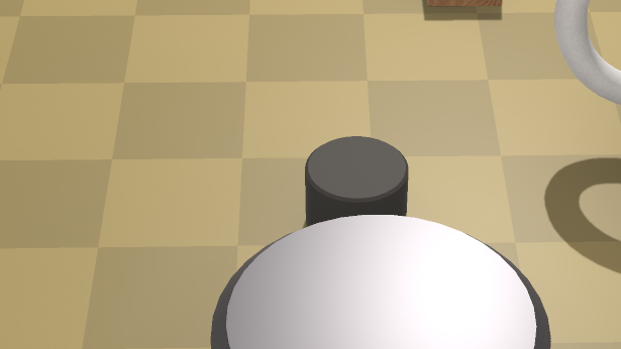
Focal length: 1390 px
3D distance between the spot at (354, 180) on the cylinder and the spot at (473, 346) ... 0.08m
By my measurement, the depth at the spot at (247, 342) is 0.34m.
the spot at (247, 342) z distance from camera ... 0.34m
